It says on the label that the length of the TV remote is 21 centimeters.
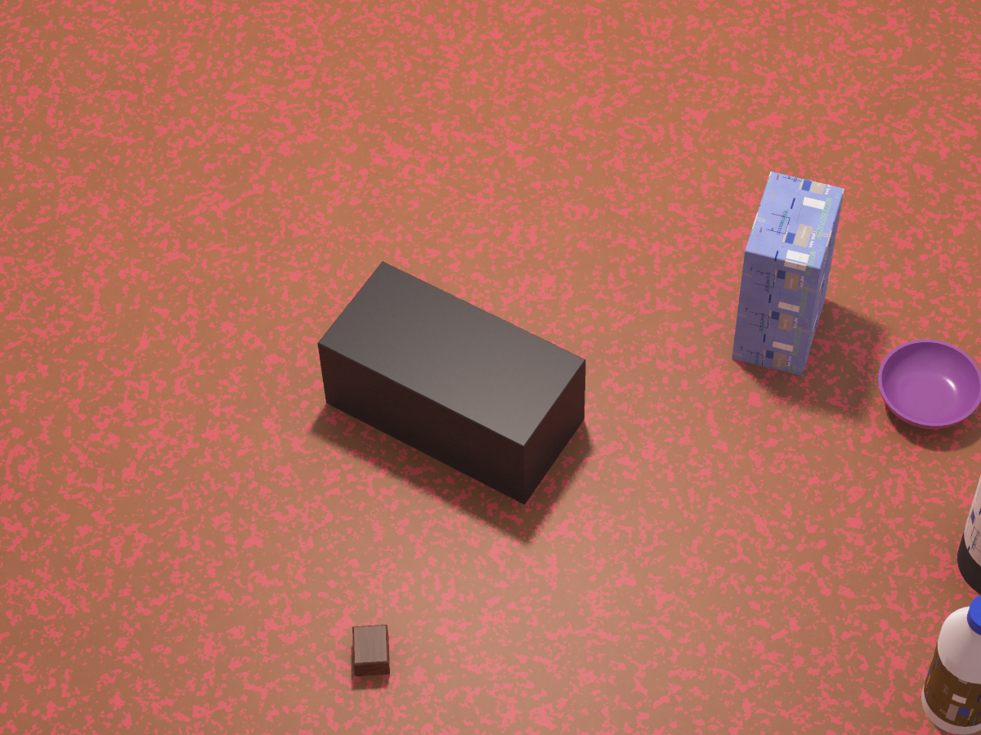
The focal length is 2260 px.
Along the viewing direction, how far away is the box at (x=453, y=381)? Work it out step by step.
True size ≈ 23.1 cm
Edges: (336, 319), (569, 439)
Size in the image = √((569 − 336)² + (439 − 319)²) = 262 px
Distance from the camera = focal length × true size ÷ size in the image = 2260 × 23.1 ÷ 262 = 199.3 cm
